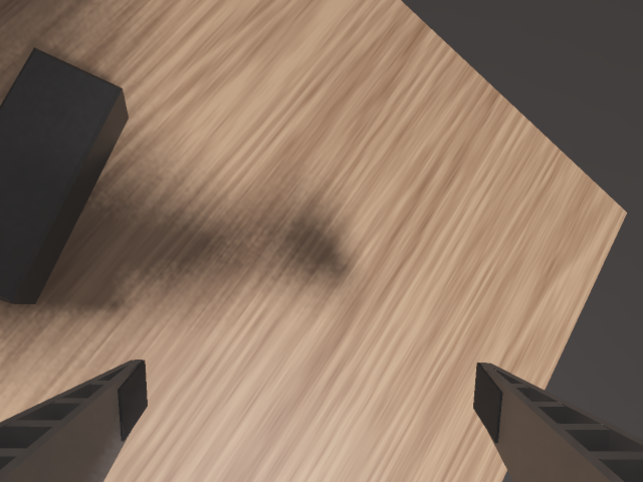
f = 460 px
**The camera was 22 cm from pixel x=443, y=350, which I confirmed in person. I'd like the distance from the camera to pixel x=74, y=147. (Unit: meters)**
~0.153 m.

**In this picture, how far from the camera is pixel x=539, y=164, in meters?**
~0.254 m.

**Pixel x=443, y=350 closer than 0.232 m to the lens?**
Yes.

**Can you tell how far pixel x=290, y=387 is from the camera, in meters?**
~0.195 m.

